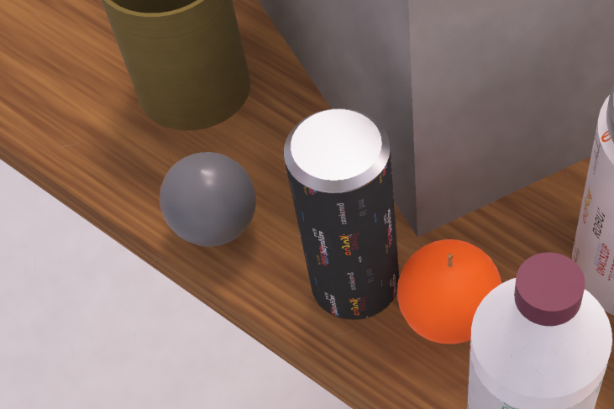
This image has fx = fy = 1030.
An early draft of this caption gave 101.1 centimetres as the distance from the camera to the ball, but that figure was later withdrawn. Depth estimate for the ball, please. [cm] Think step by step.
Real span ≈ 5.5 cm
Edges: (174, 165), (241, 232)
Span in the image = √((241 - 174)² + (232 - 165)²) = 95 px
Depth = focal length · real span / span in the image = 1030 · 5.5 / 95 = 59.6 cm
